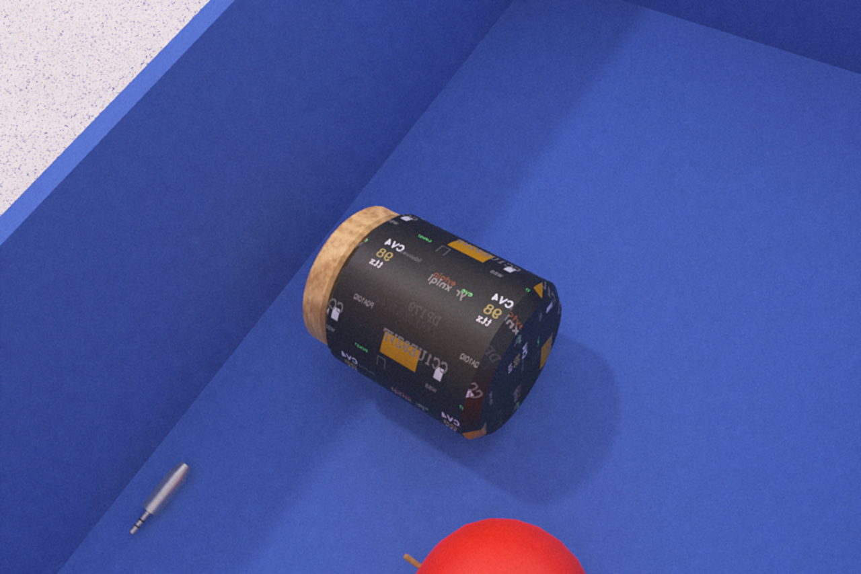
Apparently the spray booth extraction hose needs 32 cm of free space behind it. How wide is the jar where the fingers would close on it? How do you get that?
Depth ≈ 37.0 cm
Endpoints: (390, 391), (465, 240)
Size in the image = √((465 - 390)² + (391 - 240)²) = 169 px
Focal length ≈ 790 px
Physical size = depth · size in the image / focal length = 37.0 · 169 / 790 = 7.9 cm
